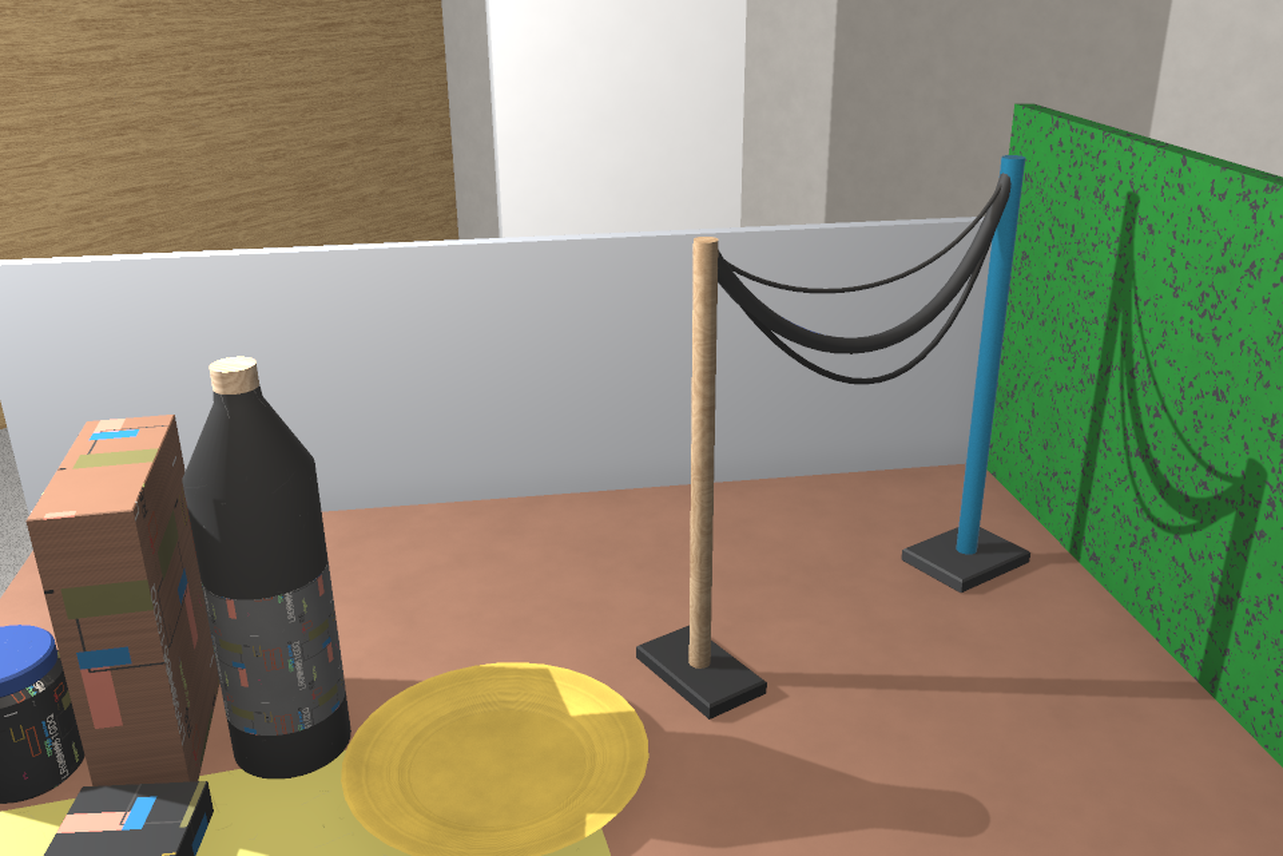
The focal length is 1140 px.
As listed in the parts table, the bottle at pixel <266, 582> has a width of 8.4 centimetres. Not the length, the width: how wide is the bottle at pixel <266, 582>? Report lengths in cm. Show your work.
True size ≈ 8.4 cm (your figure)
There's nothing to calculate: the width is 8.4 cm.
